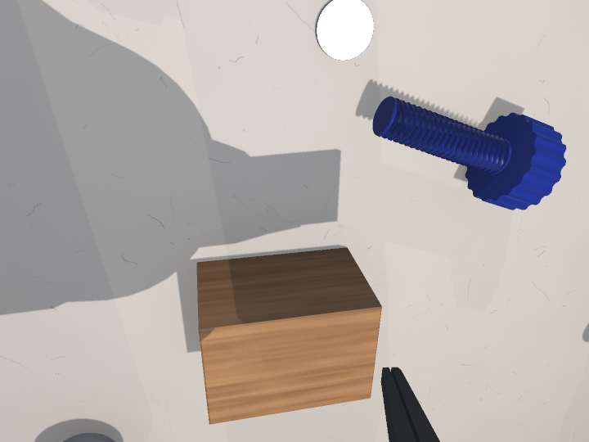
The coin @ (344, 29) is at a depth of 17.3 centimetres.
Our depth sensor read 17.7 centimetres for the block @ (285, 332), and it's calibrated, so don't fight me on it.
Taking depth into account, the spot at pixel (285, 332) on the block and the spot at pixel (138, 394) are 11 centimetres apart.
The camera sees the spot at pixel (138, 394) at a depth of 23.9 centimetres.
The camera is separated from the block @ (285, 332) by 17.7 centimetres.
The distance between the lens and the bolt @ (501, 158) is 18.6 centimetres.
